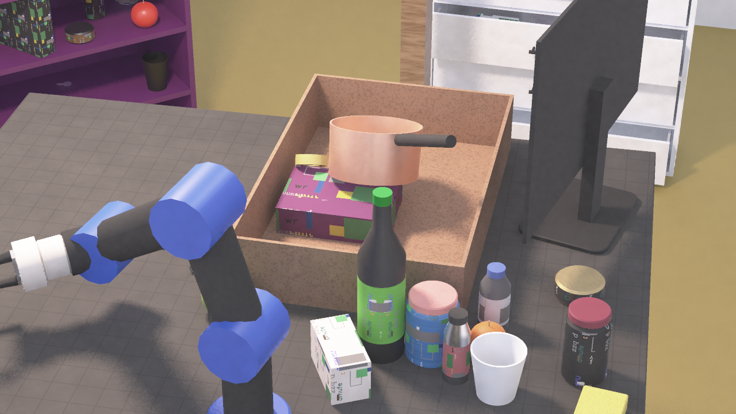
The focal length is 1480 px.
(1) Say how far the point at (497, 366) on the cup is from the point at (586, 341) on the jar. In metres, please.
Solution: The straight-line distance between the point at (497, 366) on the cup and the point at (586, 341) on the jar is 0.15 metres.
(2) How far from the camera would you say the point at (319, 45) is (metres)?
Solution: The camera sees the point at (319, 45) at a depth of 5.24 metres.
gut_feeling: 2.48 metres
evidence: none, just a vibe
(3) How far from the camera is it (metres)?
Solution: The point at (319, 45) sits 5.24 metres from the camera.
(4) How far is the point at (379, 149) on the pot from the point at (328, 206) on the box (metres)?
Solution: The distance from the point at (379, 149) on the pot to the point at (328, 206) on the box is 0.14 metres.
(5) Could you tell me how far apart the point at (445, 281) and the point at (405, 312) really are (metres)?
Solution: In the real scene, the point at (445, 281) and the point at (405, 312) are separated by 0.1 metres, point to point.
